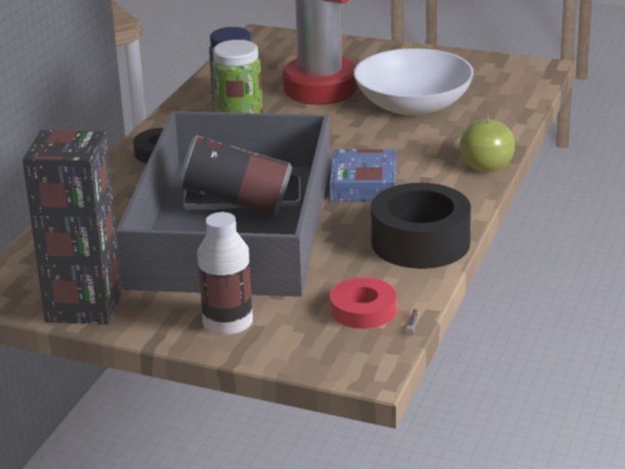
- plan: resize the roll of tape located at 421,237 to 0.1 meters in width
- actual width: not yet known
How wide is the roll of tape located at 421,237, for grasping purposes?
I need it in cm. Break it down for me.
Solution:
Depth ≈ 158.7 cm
Endpoints: (371, 225), (470, 225)
Size in pixels = 470 - 371 = 99 px
Focal length ≈ 1420 px
Real size = depth · size in pixels / focal length = 158.7 · 99 / 1420 = 11.1 cm
